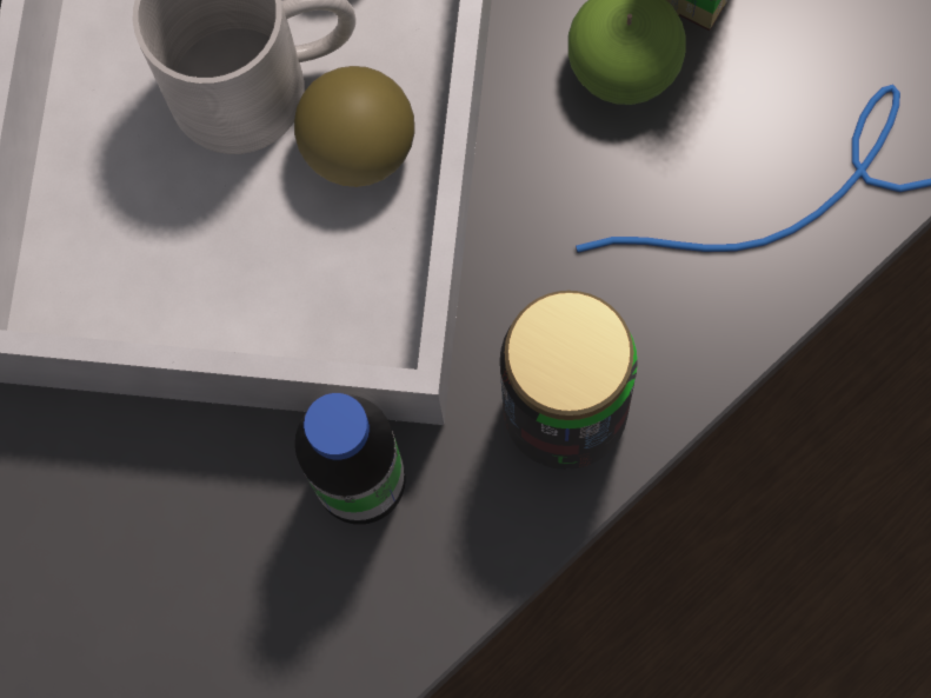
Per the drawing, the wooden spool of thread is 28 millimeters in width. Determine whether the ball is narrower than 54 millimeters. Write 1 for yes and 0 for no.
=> 0
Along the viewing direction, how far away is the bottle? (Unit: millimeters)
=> Approximately 1003 millimeters.
